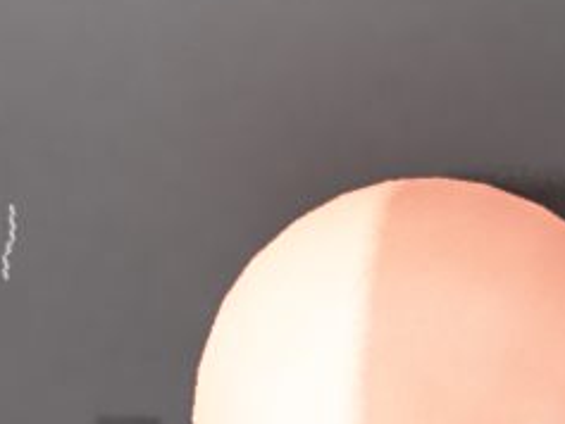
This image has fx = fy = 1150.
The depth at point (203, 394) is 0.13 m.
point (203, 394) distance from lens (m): 0.13
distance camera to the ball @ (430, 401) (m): 0.11
